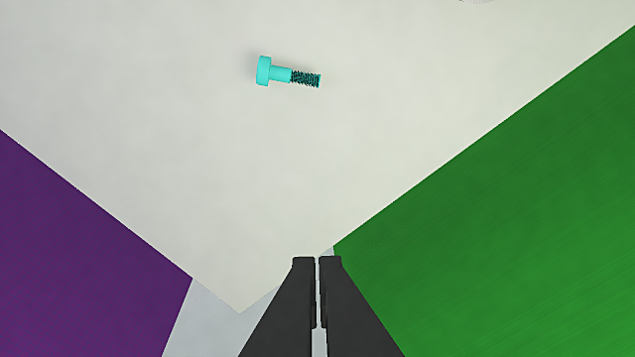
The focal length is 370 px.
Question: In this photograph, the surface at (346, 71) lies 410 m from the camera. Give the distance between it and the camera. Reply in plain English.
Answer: It looks closer to 407 mm, so I'd double-check that 410 m.

